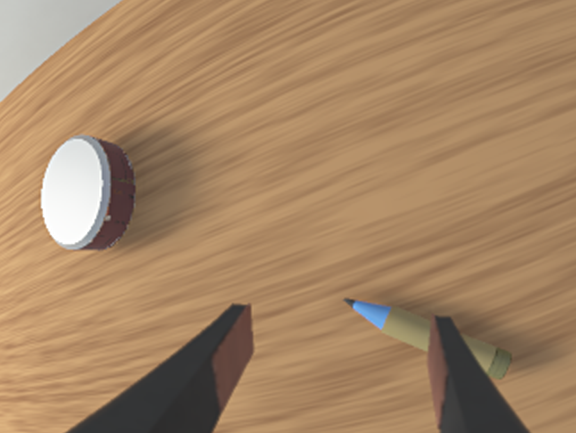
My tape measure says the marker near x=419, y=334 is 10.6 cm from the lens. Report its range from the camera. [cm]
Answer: 10.6 centimeters
